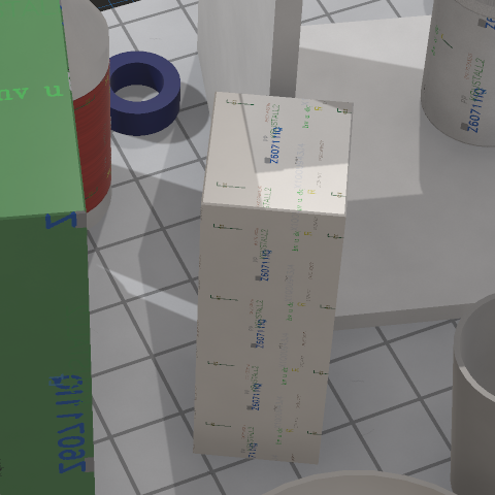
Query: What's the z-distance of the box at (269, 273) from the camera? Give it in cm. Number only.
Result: 99.3
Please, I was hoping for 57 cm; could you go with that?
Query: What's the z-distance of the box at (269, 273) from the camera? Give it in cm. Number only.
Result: 99.3
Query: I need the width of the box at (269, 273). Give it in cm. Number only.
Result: 6.4
